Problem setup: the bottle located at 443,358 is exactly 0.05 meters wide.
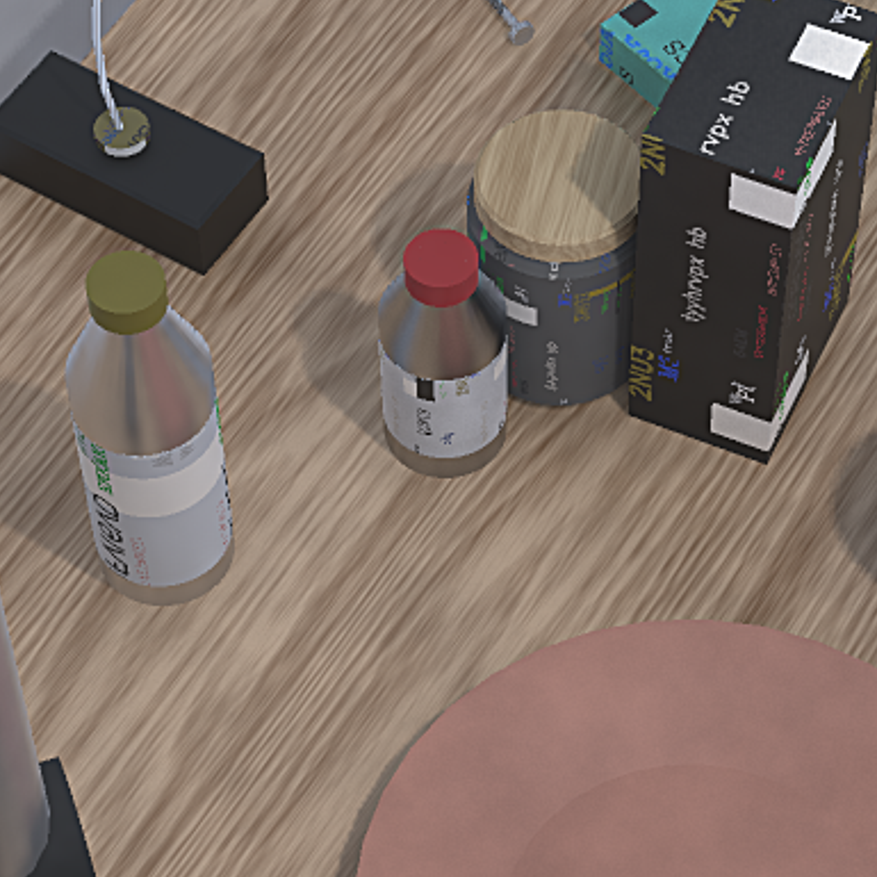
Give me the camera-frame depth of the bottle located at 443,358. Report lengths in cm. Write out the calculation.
Physical size = 5.0 cm (given)
Edge pixels: (381, 353), (506, 353)
Size in pixels = 506 - 381 = 125 px
Focal length ≈ 3360 px
Depth = focal length * physical size / size in pixels = 3360 * 5.0 / 125 = 134.4 cm
